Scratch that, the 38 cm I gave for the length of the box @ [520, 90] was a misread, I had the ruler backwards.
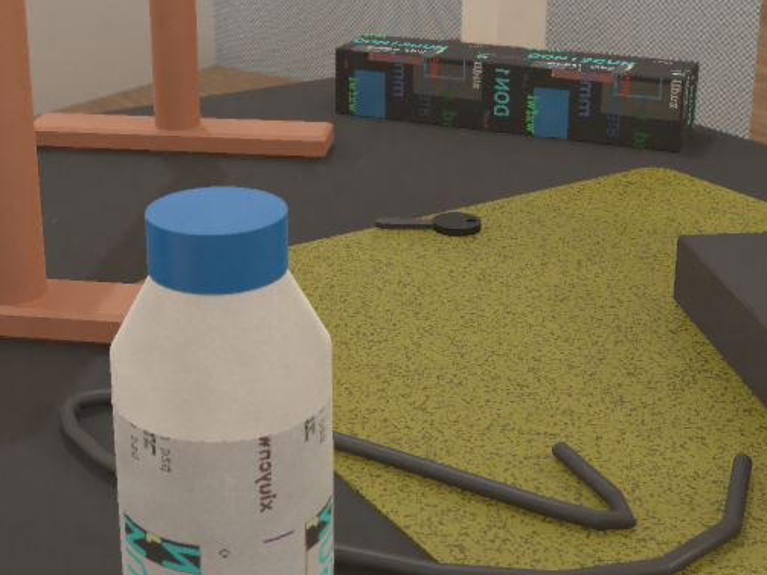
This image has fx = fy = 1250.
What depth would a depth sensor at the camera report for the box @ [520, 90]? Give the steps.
Physical size ≈ 19.4 cm
Edge pixels: (336, 77), (693, 107)
Apparent size = √((693 - 336)² + (107 - 77)²) = 358 px
Distance from the camera = focal length · physical size / apparent size = 1250 · 19.4 / 358 = 67.7 cm
